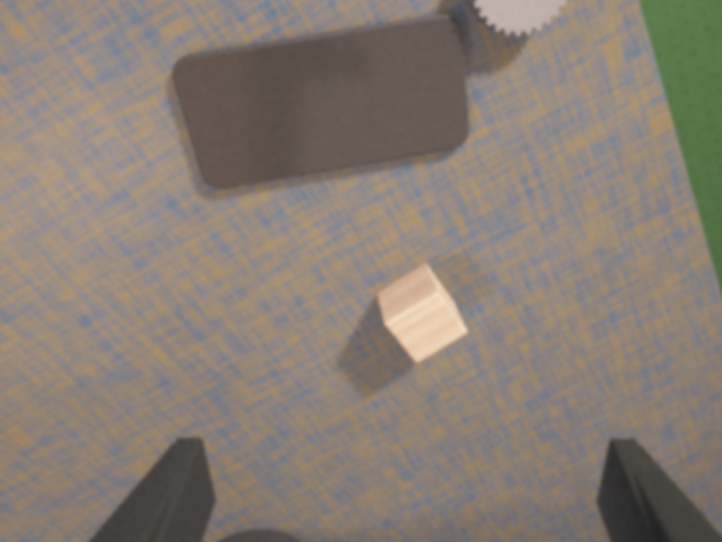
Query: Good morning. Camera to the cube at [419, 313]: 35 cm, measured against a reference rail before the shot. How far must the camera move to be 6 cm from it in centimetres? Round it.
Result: 29 cm
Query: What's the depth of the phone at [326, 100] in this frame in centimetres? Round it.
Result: about 31 cm
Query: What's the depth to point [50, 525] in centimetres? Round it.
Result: about 46 cm
